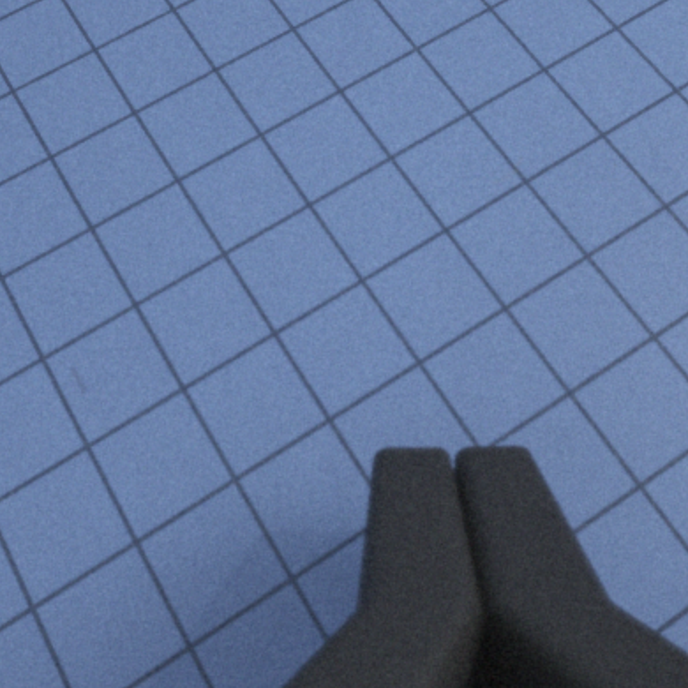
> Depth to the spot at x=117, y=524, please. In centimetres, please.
10 centimetres from the camera.
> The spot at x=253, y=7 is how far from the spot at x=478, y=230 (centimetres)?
About 5.9 centimetres, straight-line.
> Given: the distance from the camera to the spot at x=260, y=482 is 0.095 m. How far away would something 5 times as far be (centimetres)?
That comes to 47.5 centimetres.
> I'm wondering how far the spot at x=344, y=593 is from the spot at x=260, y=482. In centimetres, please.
1.8 centimetres
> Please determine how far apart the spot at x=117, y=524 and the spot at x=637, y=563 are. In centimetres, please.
It comes to 6.8 centimetres.
